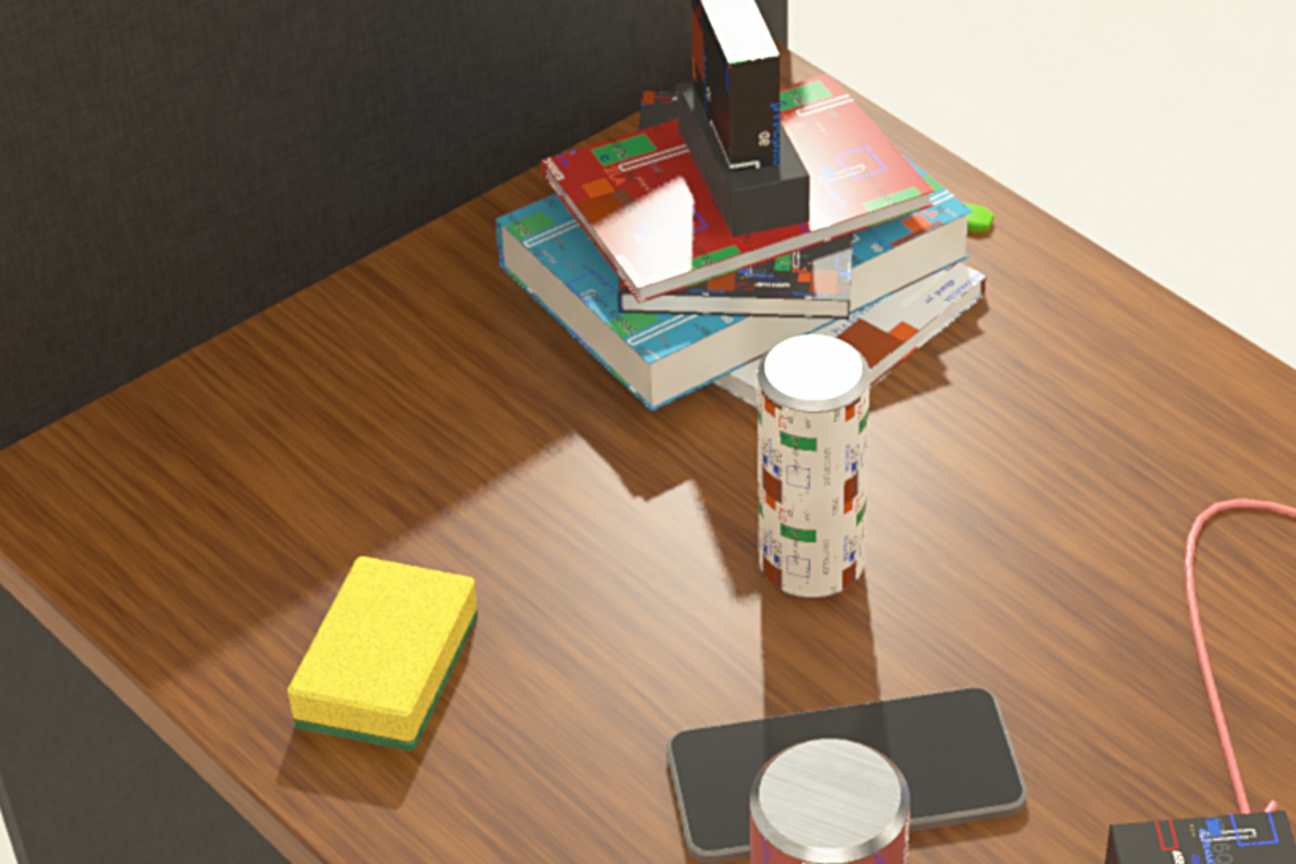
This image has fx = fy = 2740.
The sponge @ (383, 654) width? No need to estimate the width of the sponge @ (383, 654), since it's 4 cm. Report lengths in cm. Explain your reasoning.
Actual span = 4.0 cm, as given
Answer: 4.0 cm
